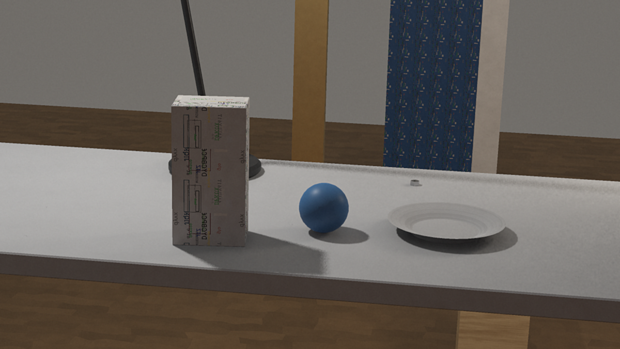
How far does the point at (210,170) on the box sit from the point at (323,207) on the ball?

0.16 metres

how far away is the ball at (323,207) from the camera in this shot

1.4 metres

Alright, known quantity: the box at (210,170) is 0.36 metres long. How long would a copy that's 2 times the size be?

0.72 metres

